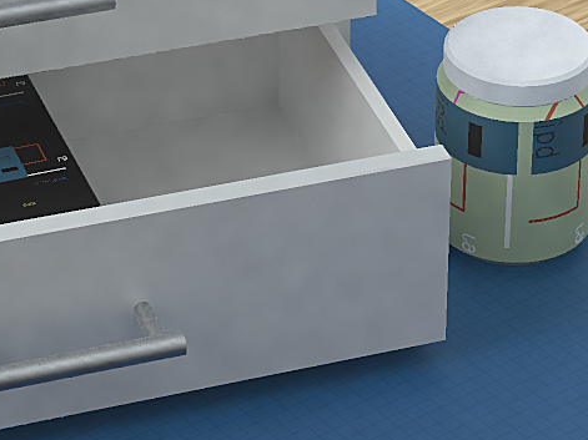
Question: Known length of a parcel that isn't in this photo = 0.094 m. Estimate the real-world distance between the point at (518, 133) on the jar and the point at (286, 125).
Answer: Roughly 0.17 m in a straight line.

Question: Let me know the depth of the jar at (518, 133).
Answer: Maybe 1.53 m.

